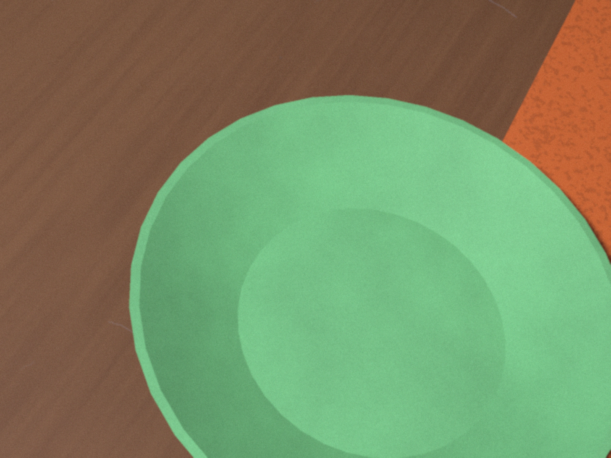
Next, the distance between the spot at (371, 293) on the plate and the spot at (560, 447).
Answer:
8 centimetres.
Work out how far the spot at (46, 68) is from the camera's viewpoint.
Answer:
37.8 centimetres.
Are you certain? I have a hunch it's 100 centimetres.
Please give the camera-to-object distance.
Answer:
37.8 centimetres.
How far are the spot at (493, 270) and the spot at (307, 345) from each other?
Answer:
7.5 centimetres.
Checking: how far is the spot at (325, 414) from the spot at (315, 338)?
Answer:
2.7 centimetres.
